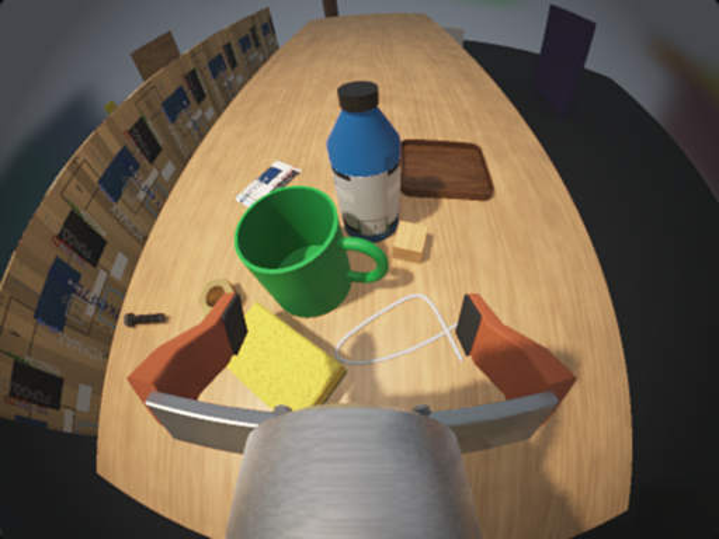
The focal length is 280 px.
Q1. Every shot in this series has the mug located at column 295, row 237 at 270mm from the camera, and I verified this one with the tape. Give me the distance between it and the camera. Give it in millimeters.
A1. 270

